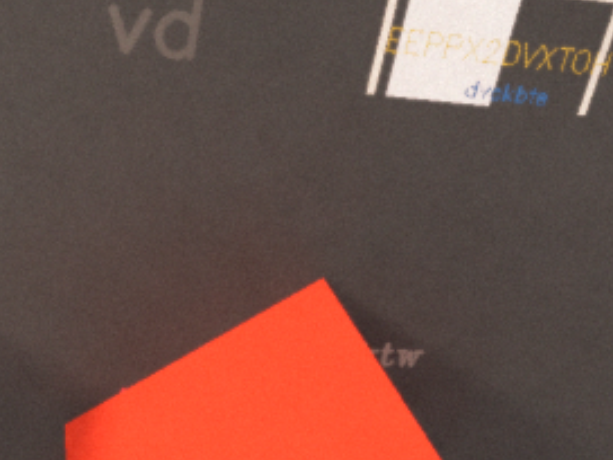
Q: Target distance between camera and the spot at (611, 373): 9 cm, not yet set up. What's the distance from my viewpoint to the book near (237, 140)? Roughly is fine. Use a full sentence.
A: Measured from the camera, the book near (237, 140) is 10 cm away.
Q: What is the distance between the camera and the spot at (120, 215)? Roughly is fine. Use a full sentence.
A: In camera coordinates, the spot at (120, 215) has a depth of 10 cm.
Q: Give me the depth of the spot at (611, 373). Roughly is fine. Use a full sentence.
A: The spot at (611, 373) sits 14 cm from the camera.
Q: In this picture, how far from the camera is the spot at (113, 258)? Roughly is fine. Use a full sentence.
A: The depth at the spot at (113, 258) is 10 cm.
